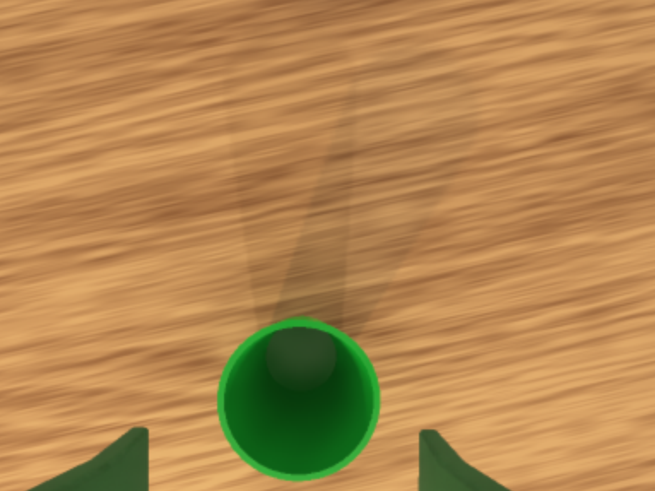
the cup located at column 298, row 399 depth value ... 259 mm
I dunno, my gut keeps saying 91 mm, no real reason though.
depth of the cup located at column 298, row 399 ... 259 mm
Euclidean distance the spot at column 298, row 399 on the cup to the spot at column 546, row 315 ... 166 mm
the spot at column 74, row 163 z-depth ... 270 mm
